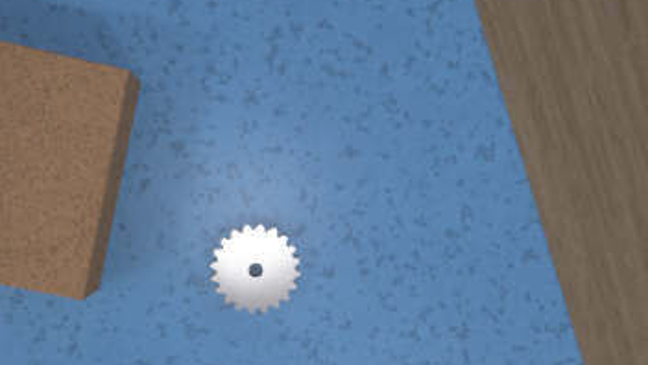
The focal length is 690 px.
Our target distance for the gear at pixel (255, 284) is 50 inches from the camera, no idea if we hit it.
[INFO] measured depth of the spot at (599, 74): 46.6 inches
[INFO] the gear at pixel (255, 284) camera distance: 15.6 inches
